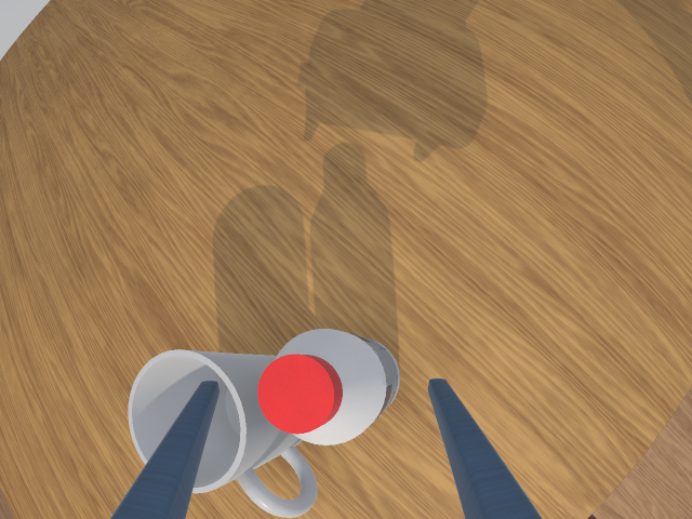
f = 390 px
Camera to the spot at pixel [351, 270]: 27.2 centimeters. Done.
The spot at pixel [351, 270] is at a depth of 27.2 centimeters.
